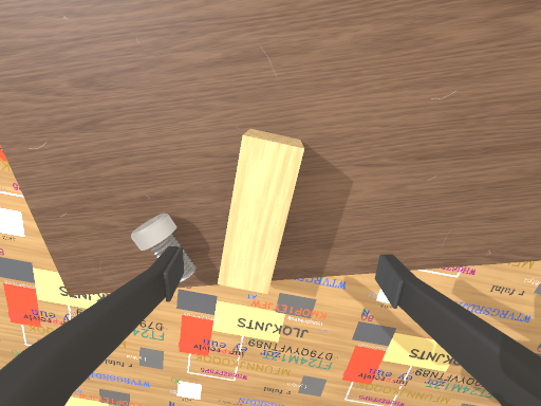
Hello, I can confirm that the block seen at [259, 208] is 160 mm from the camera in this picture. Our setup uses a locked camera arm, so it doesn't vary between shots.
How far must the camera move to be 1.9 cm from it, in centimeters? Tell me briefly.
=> That would be 14.1 cm.
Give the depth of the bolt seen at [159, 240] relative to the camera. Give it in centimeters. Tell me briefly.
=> It's 18.2 cm away.
